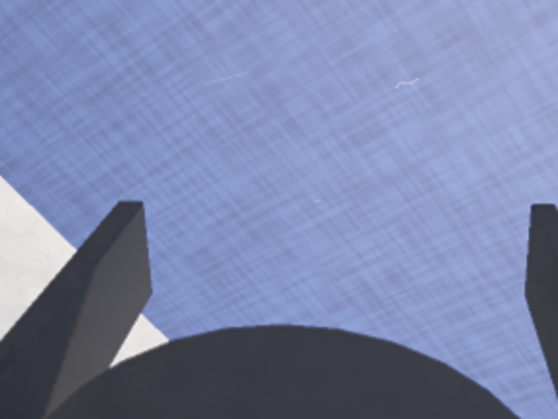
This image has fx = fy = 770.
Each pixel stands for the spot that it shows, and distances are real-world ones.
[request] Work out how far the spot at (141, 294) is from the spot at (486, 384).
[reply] roughly 9.6 inches
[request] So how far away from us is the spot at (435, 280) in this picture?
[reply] roughly 13 inches
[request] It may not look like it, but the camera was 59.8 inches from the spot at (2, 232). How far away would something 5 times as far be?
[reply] 299 inches
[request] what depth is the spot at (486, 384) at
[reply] roughly 14.2 inches
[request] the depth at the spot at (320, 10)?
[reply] roughly 10.7 inches
